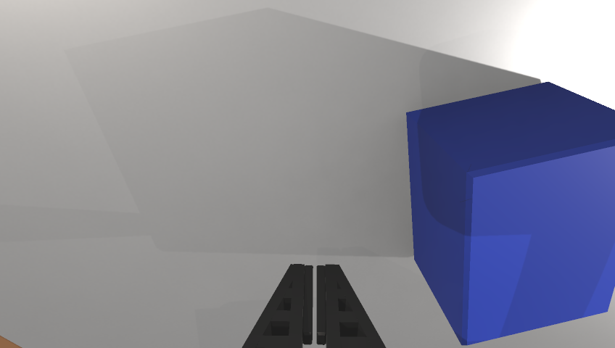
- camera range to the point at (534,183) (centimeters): 8
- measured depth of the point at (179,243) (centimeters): 12
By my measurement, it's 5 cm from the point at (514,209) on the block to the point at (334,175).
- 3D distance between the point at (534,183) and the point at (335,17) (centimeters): 6
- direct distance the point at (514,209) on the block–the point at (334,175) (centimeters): 5
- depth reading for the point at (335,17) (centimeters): 10
